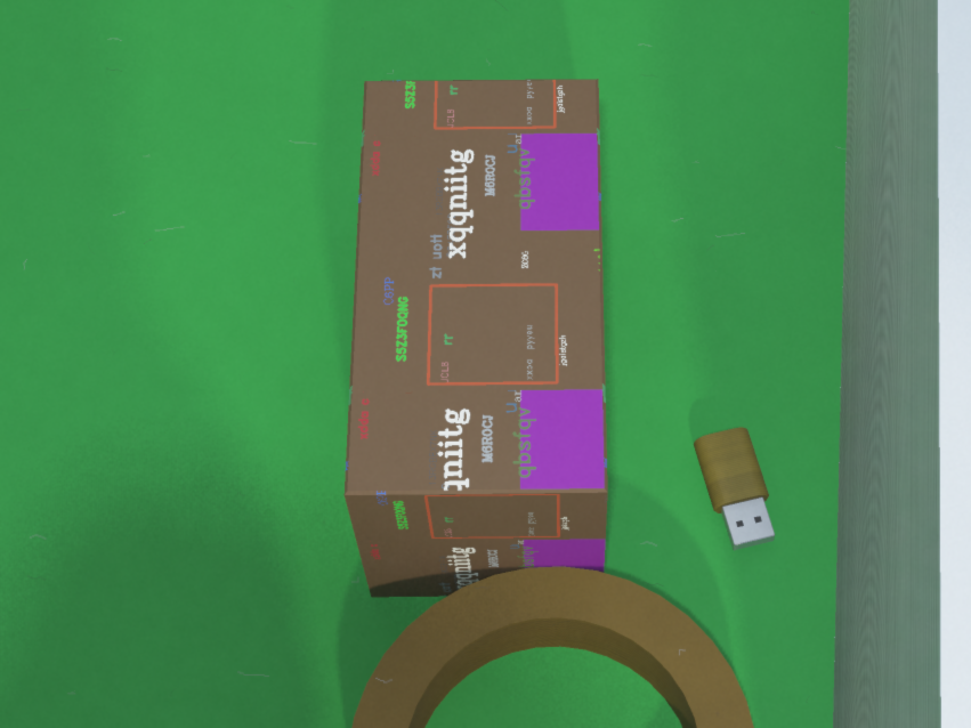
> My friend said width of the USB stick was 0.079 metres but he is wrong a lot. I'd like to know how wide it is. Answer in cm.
1.6
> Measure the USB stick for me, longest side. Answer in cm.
3.4
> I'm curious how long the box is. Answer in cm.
13.6
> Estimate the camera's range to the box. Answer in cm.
48.9
